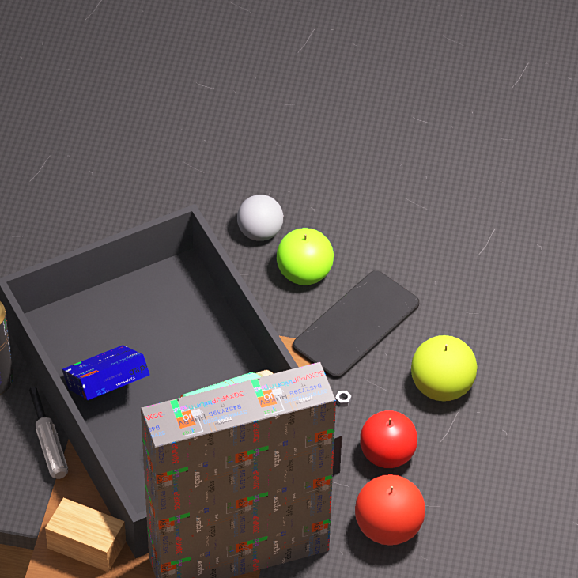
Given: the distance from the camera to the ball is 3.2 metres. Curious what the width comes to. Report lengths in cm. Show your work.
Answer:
Distance ~ 320.0 cm, as given
Opposite edges: (244, 201), (275, 233)
Span in pixels = sqrt((275 - 244)**2 + (233 - 201)**2) = 45 px
Focal length ~ 2630 px
Real span = distance * span in pixels / focal length = 320.0 * 45 / 2630 = 5.5 cm
